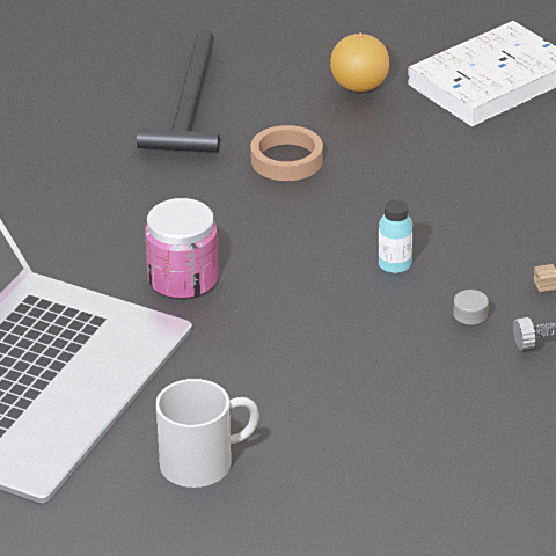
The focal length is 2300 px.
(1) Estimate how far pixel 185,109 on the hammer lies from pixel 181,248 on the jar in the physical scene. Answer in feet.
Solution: Approximately 1.3 ft
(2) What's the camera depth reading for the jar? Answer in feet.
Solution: Approximately 9.3 ft
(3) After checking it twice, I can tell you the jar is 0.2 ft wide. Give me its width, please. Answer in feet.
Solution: 0.2 ft
